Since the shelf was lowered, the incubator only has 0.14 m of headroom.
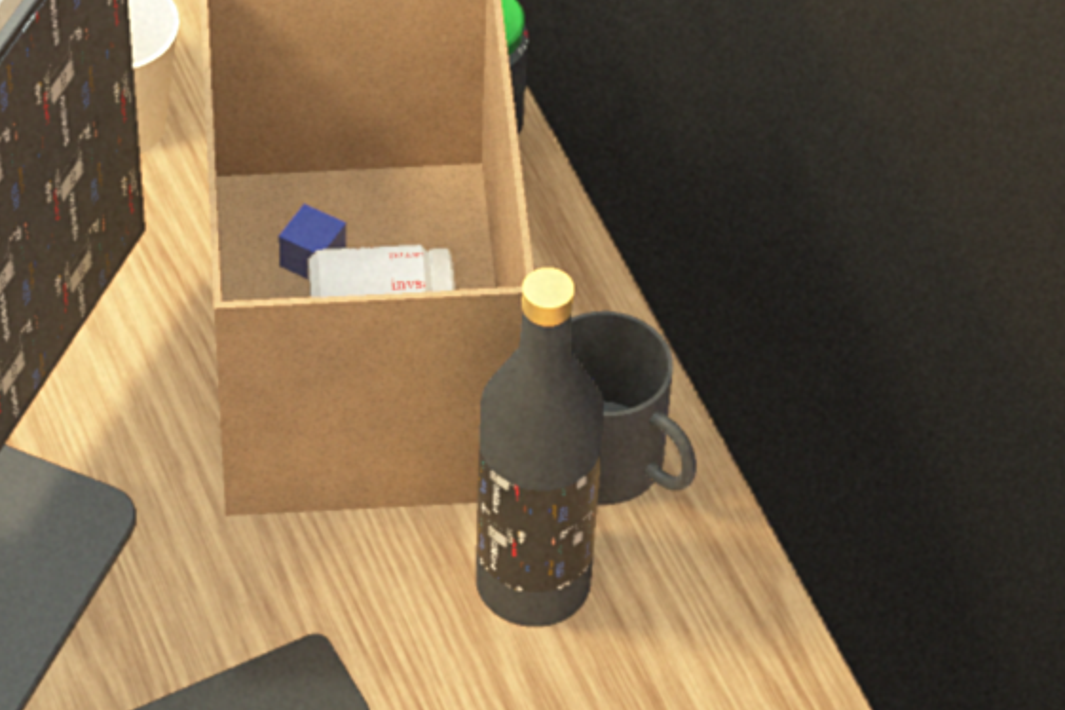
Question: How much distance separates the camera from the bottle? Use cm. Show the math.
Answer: Real span ≈ 7.5 cm
Endpoints: (478, 444), (600, 451)
Apparent span = √((600 - 478)² + (451 - 444)²) = 122 px
Focal length ≈ 3670 px
Depth = focal length × real span / apparent span = 3670 × 7.5 / 122 = 225.6 cm
